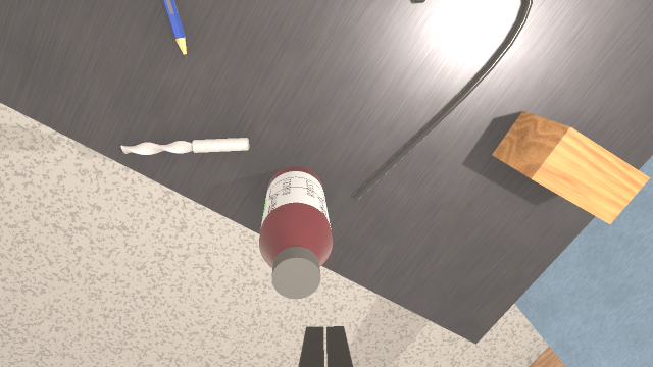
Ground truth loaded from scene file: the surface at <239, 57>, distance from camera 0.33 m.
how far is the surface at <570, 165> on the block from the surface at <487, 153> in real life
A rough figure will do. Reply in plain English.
From the surface at <570, 165> on the block to the surface at <487, 153> it is 0.08 m.
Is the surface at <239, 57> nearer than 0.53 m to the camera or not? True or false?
true
